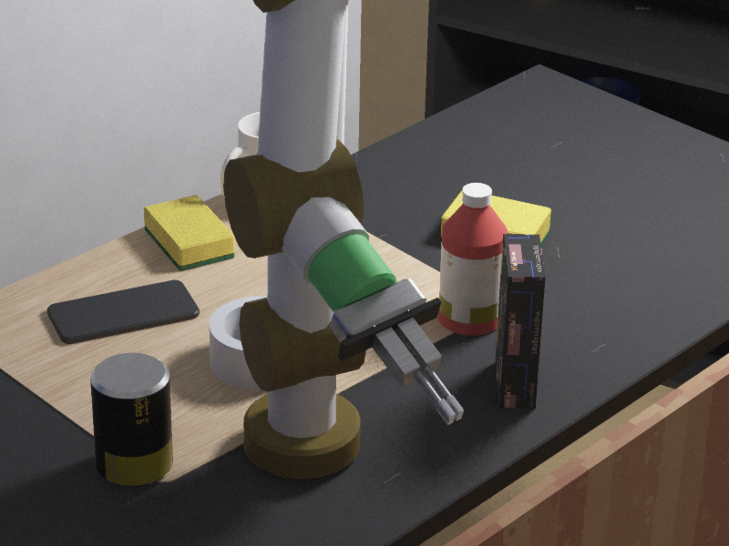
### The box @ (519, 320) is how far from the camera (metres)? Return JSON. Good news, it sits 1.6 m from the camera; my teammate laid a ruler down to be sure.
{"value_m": 1.6}

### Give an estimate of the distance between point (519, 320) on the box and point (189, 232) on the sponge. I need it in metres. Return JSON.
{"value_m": 0.36}

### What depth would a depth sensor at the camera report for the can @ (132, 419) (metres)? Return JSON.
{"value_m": 1.51}

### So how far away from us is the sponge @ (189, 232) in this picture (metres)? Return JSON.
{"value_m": 1.82}

